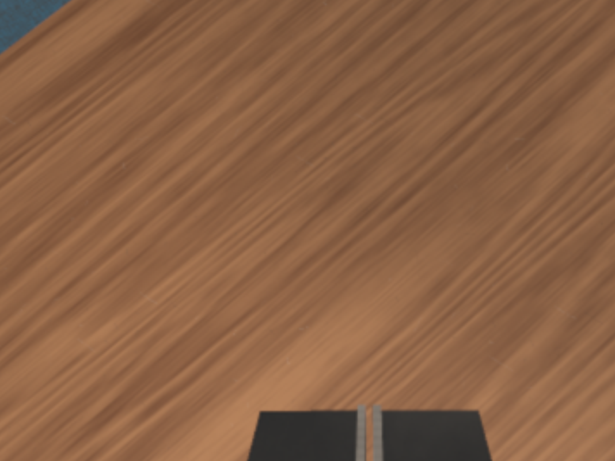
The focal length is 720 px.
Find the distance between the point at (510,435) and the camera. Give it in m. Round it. ~0.35 m
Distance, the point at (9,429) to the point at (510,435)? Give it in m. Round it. ~0.27 m
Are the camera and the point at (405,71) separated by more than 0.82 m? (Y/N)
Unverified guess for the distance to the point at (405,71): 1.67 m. N
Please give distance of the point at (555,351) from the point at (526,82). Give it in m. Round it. ~0.16 m
